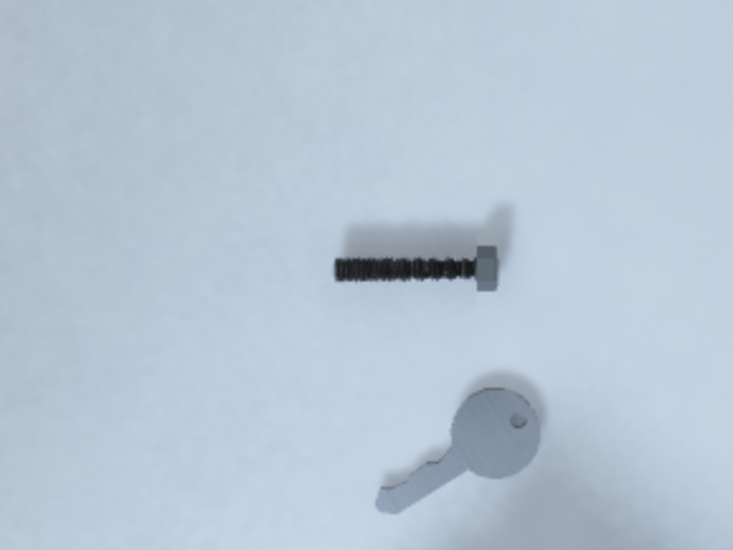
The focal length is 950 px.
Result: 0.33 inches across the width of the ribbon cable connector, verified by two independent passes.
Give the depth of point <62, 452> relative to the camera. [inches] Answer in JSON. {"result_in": 9.5}
